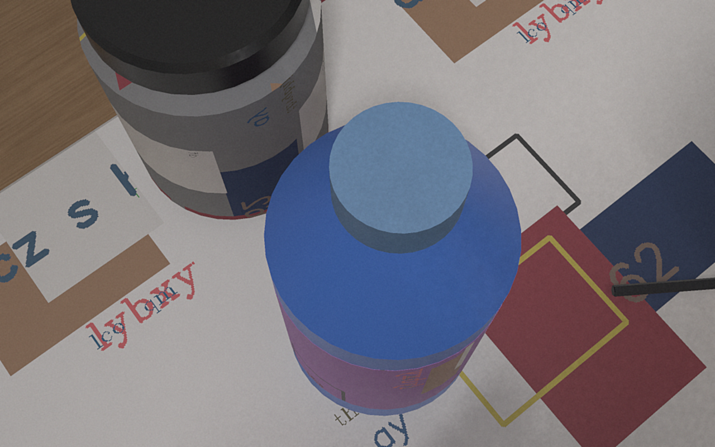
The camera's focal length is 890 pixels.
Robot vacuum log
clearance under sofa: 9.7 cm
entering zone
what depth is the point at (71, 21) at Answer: around 110.4 cm
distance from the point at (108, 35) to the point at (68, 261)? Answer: around 11.7 cm
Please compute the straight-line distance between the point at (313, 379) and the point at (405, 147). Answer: around 12.7 cm
